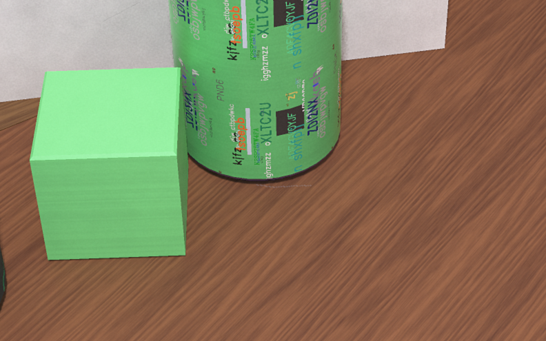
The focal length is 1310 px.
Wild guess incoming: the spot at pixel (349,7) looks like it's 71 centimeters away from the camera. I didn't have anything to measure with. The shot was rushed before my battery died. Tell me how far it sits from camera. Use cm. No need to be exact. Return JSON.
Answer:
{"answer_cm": 63}
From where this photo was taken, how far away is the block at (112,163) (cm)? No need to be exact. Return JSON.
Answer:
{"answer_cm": 51}
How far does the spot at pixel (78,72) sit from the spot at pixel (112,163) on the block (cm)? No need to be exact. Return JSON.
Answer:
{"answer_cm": 6}
